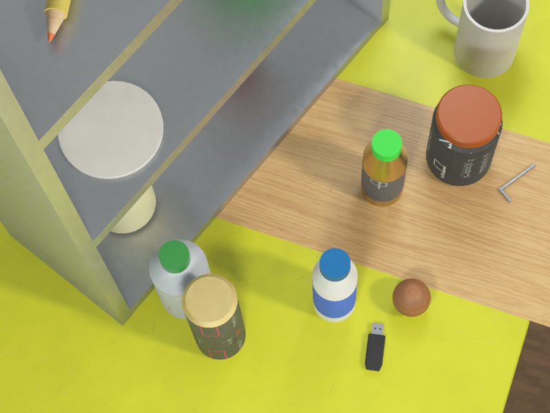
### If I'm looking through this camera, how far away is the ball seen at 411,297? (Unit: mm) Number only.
1249

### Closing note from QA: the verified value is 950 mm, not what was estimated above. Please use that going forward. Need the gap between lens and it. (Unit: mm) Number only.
950

